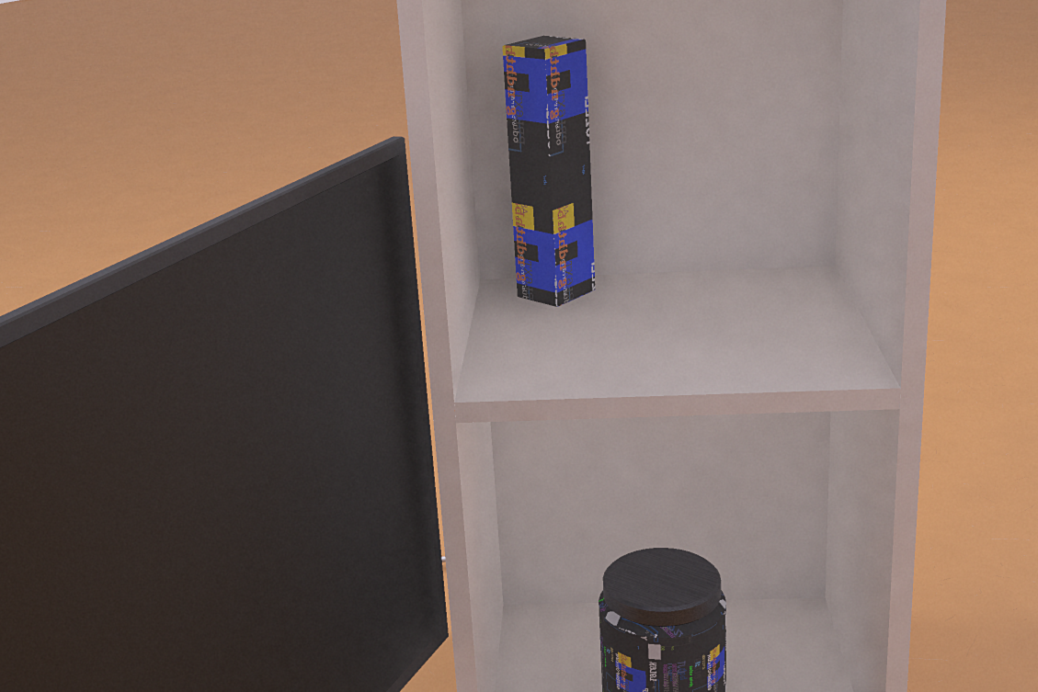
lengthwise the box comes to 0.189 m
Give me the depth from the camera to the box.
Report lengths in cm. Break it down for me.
Actual span ~ 18.9 cm, as given
Opposite edges: (543, 36), (559, 305)
Apparent span = sqrt((559 - 543)**2 + (305 - 36)**2) = 269 px
Focal length ~ 1360 px
Depth = focal length * actual span / apparent span = 1360 * 18.9 / 269 = 95.6 cm
